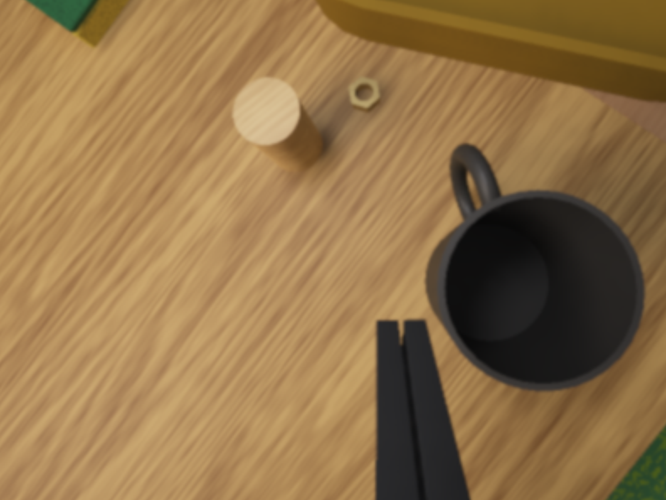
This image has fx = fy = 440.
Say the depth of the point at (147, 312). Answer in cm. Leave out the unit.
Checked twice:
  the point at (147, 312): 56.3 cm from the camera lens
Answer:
56.3
